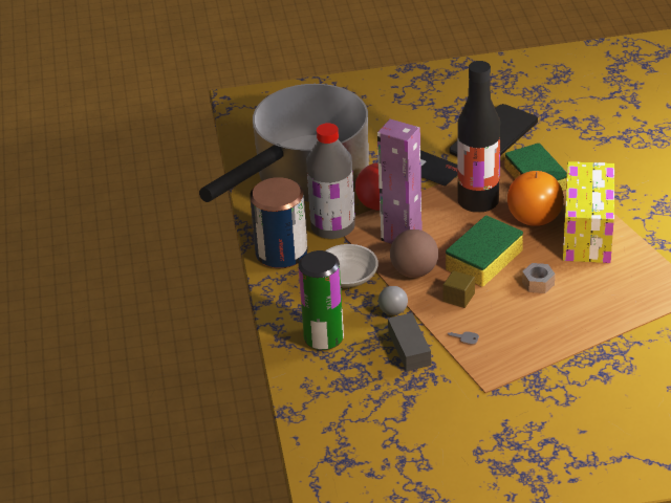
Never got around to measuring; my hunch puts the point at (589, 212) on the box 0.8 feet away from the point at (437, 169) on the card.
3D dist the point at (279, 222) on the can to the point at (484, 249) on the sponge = 0.9 feet
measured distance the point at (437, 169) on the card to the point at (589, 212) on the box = 1 foot
